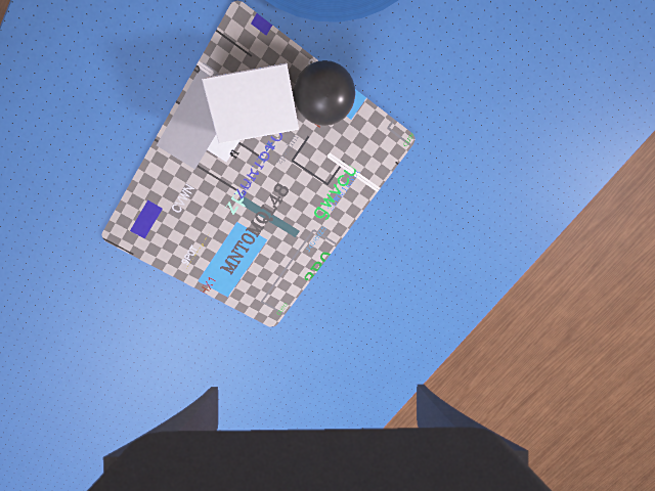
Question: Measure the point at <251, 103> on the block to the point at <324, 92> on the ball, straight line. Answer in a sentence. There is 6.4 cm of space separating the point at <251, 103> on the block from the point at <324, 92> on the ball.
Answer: It comes to 6.4 cm.

